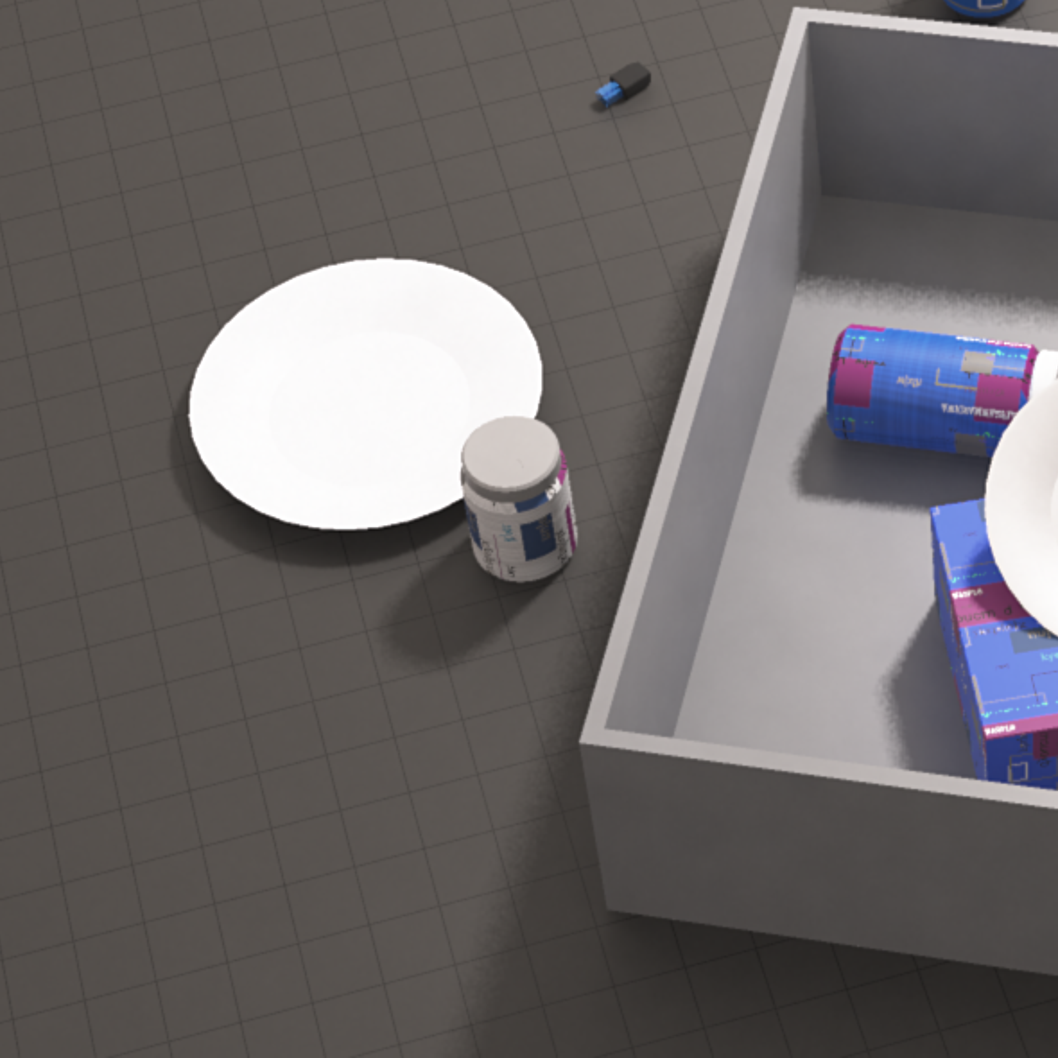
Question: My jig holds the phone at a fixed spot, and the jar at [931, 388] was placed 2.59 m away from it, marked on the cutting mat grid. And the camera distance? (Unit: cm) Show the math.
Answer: Distance from the camera = 259.0 cm (your figure)
There's nothing to calculate: the depth is 259.0 cm.
